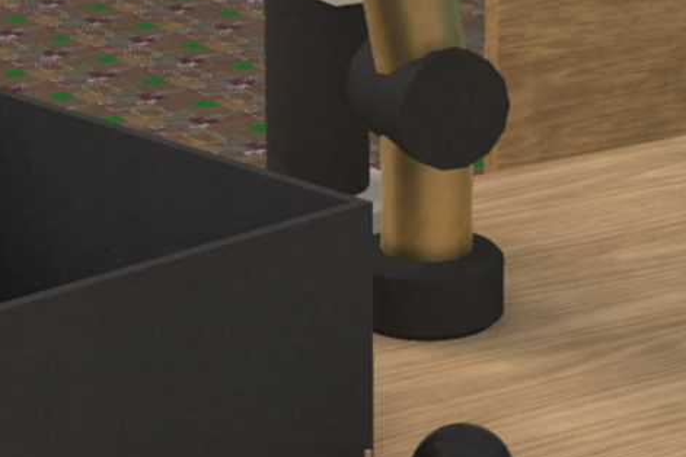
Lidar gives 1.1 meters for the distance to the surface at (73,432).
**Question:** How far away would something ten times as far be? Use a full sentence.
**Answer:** It works out to 11 meters.

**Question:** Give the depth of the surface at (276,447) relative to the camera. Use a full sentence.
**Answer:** The surface at (276,447) is at a depth of 1.177 meters.

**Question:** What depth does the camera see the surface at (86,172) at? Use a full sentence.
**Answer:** The range from the camera to the surface at (86,172) is 1.311 meters.

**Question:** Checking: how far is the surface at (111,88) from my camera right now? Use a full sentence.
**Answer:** The camera depth at the surface at (111,88) is 4.817 meters.

